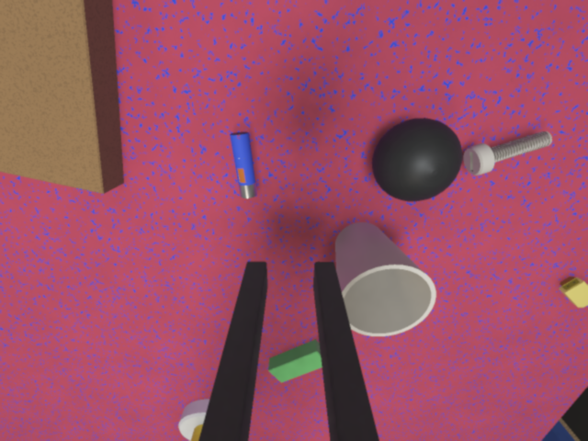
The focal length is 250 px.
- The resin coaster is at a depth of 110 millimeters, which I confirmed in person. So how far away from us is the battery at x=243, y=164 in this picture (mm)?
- 189 millimeters
